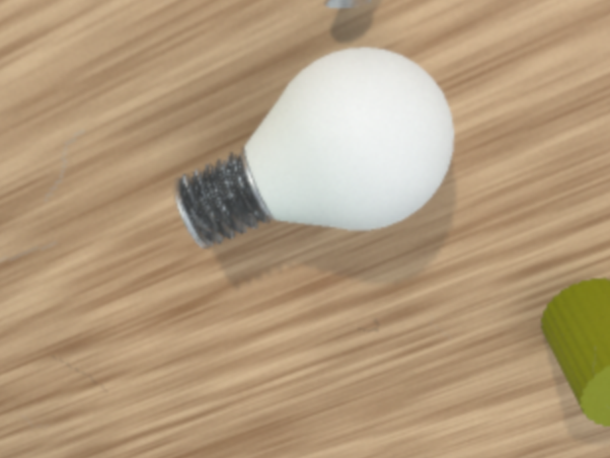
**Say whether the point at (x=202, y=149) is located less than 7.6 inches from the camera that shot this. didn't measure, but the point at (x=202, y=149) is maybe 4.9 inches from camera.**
Yes.

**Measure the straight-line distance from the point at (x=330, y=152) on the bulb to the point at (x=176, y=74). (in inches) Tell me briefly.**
About 1.4 inches.

